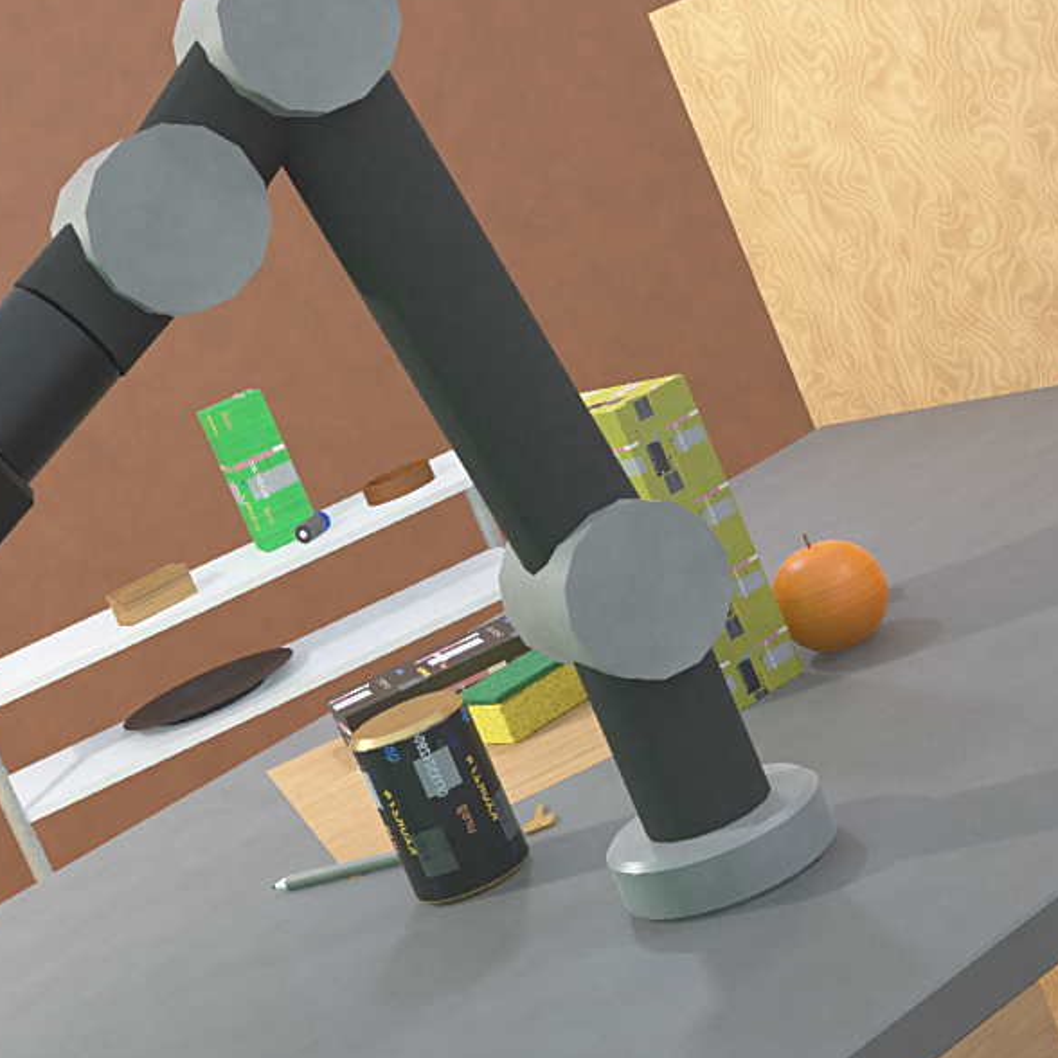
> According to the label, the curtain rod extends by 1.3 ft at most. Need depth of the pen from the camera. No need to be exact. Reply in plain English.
The camera is 5 ft from the pen.
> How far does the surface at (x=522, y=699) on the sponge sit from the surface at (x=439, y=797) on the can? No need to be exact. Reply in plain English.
Roughly 1 ft.
